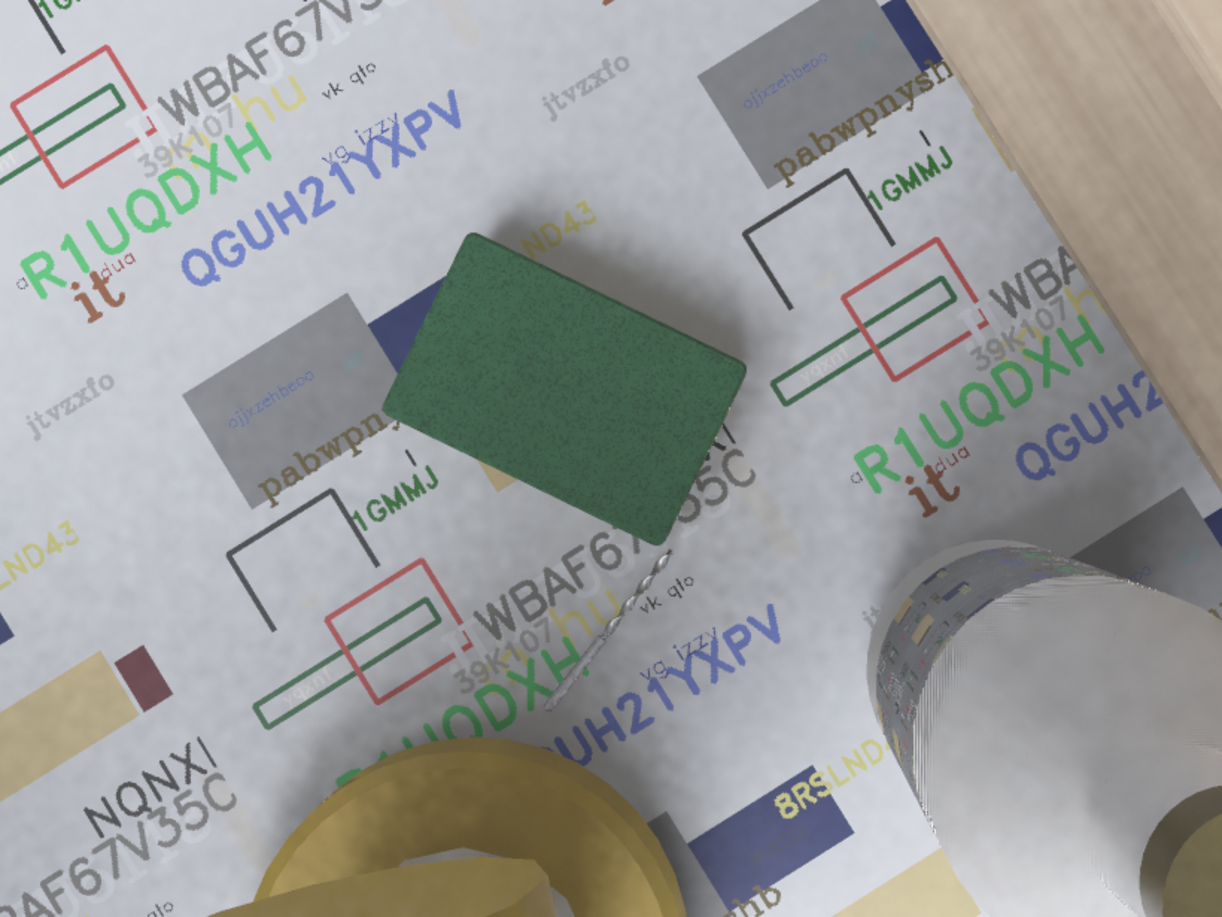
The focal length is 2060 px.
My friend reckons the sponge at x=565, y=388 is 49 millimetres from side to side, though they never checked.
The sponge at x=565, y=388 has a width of 57 millimetres.
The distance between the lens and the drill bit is 597 millimetres.
